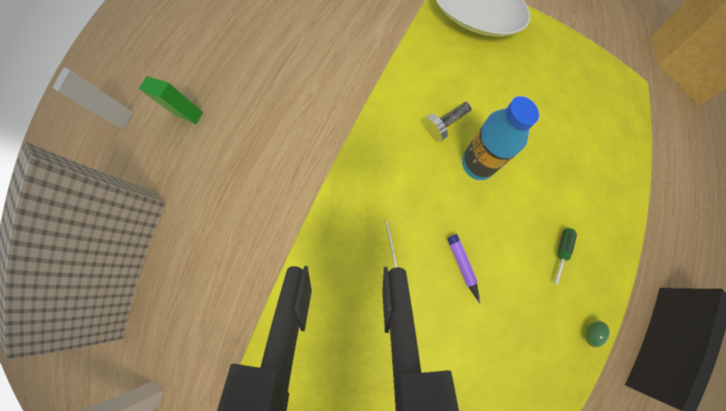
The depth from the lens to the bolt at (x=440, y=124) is 34.2 centimeters.
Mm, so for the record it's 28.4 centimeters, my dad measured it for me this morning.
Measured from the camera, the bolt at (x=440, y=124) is 28.4 centimeters away.
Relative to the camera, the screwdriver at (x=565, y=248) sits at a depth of 26.1 centimeters.
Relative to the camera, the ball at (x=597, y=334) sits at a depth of 22.6 centimeters.
